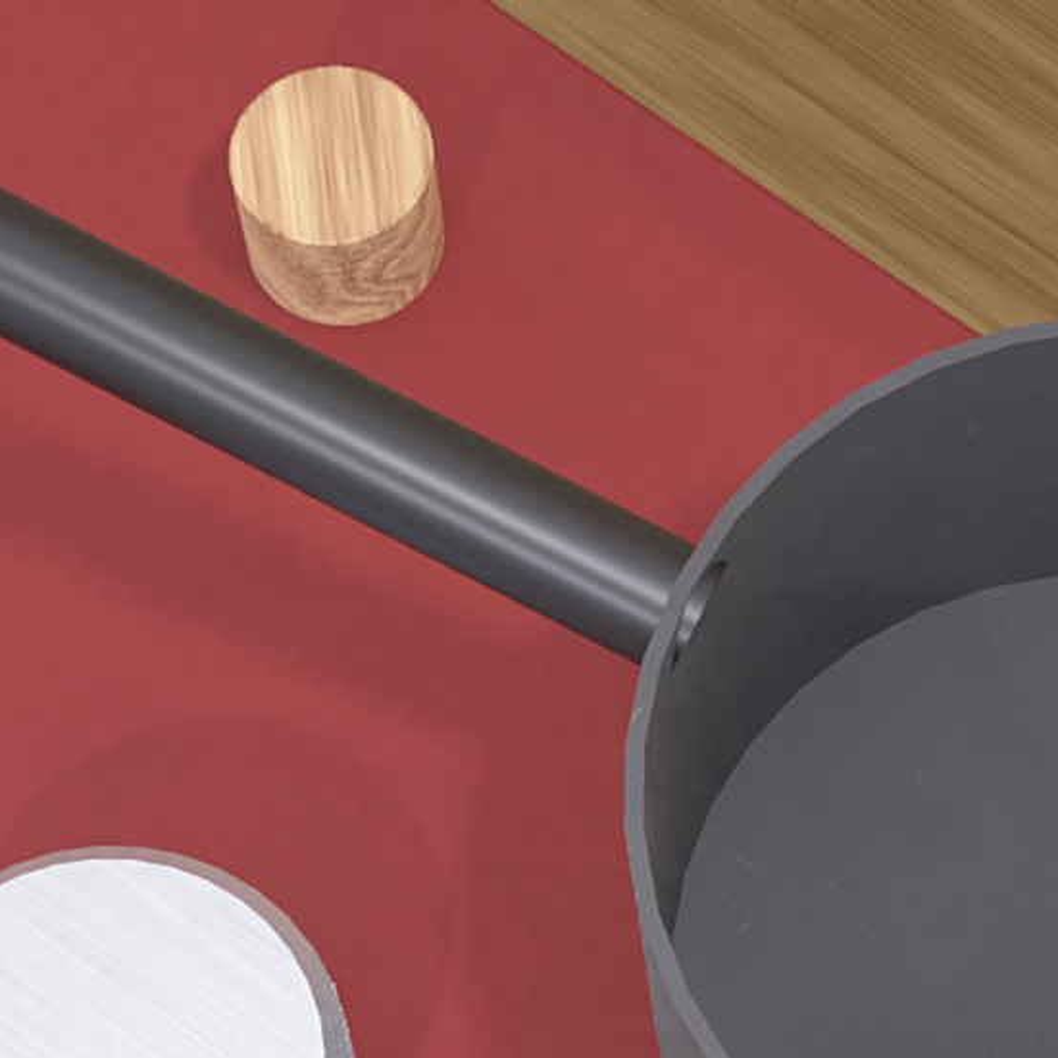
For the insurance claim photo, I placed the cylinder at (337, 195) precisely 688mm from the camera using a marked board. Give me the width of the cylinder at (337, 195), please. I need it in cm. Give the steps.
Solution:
Distance from the camera ~ 68.8 cm (given)
Edges: (240, 217), (436, 174)
Apparent size = sqrt((436 - 240)**2 + (217 - 174)**2) = 201 px
Focal length ~ 4540 px
Physical size = distance from the camera * apparent size / focal length = 68.8 * 201 / 4540 = 3.0 cm
